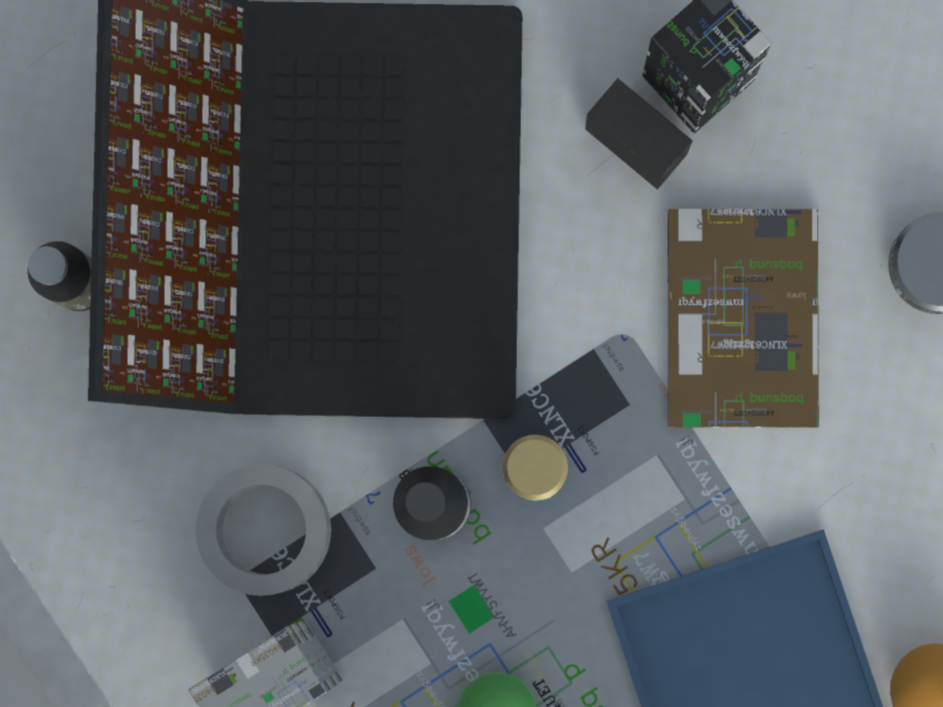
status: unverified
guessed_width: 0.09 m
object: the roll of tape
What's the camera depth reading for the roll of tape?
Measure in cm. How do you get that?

Actual size ≈ 11.3 cm
Endpoints: (196, 530), (330, 530)
Size in pixels = 330 − 196 = 134 px
Focal length ≈ 2640 px
Distance = focal length × actual size ÷ size in pixels = 2640 × 11.3 ÷ 134 = 222.6 cm
